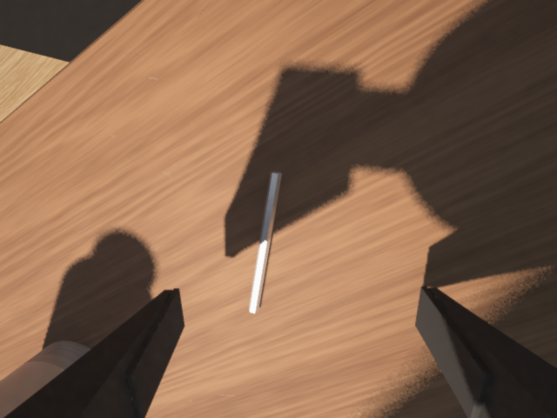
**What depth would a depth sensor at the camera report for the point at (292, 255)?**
Approx. 125 mm.

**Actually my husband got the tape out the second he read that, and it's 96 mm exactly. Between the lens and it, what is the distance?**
96 mm.

